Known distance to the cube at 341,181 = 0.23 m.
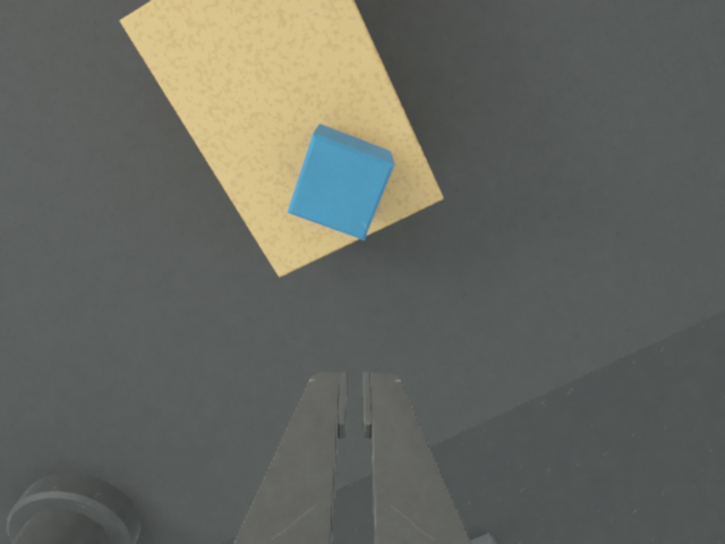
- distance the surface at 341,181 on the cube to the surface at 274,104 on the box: 0.06 m
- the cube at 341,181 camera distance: 0.23 m
